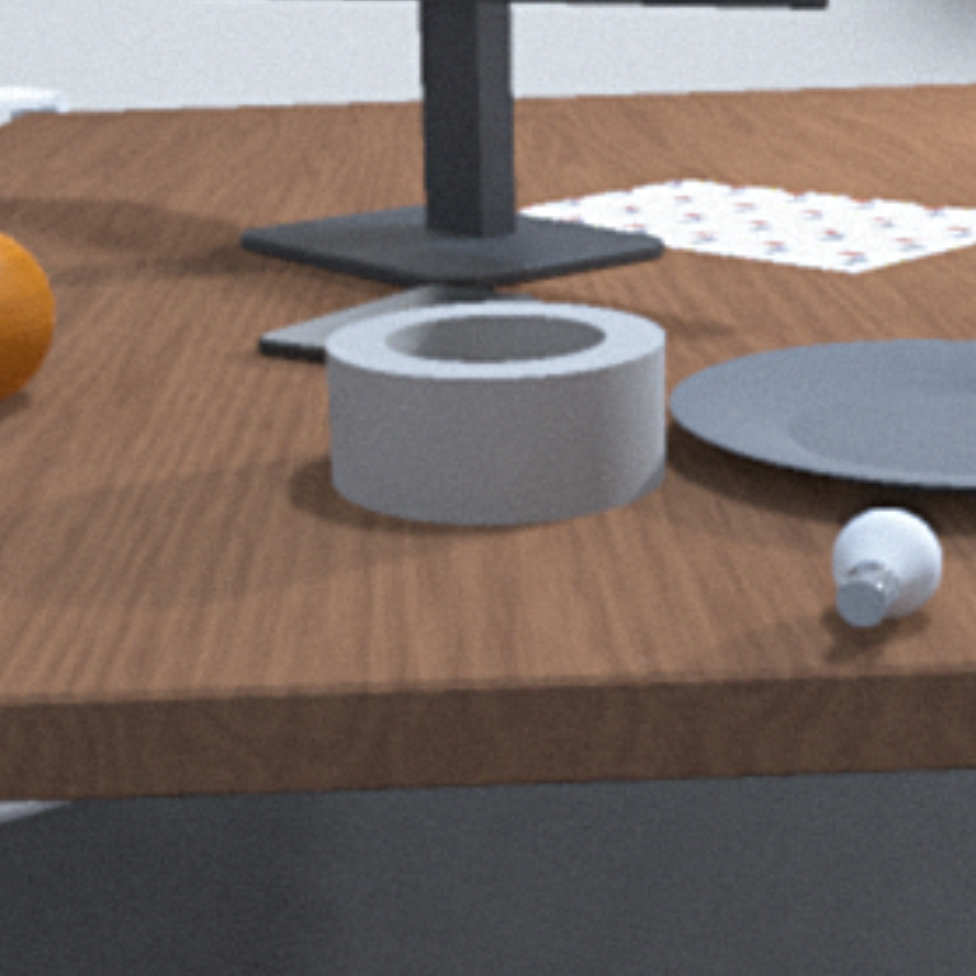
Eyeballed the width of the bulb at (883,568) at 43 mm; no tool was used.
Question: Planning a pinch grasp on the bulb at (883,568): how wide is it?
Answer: about 28 mm

